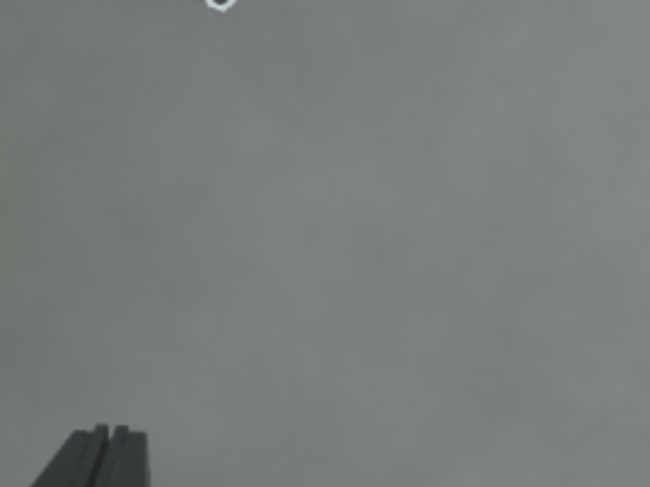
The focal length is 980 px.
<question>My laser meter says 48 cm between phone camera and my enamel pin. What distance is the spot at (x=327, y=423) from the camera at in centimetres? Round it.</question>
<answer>Looks like 41 cm.</answer>
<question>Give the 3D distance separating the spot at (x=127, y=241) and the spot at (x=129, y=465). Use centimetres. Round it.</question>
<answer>approx 27 cm</answer>
